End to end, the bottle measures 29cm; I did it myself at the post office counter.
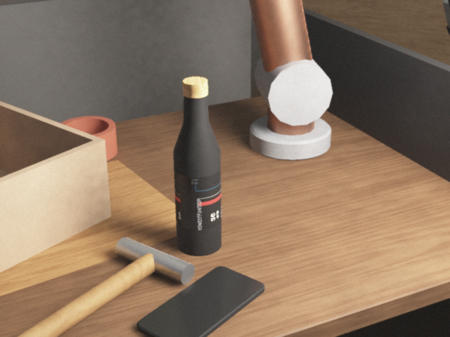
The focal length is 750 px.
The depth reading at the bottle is 114.8cm.
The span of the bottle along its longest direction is 29cm.
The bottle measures 7.2cm across.
